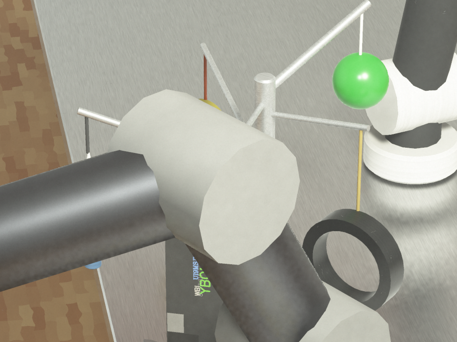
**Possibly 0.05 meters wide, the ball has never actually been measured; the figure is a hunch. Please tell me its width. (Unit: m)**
0.06 meters.

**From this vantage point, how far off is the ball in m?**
1.91 meters.

